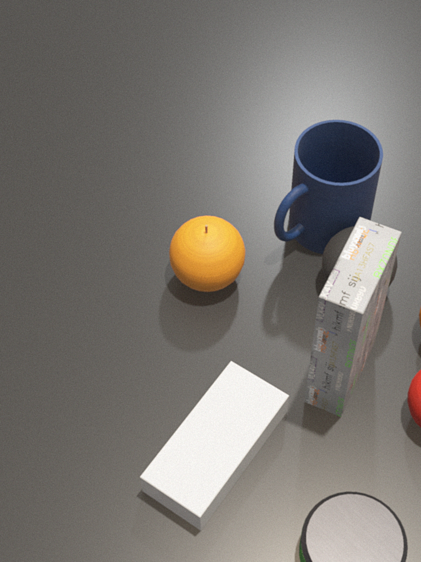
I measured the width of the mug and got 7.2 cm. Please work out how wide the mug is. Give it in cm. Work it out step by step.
Physical size = 7.2 cm (your figure)
No estimate is needed, so the answer is 7.2 cm.
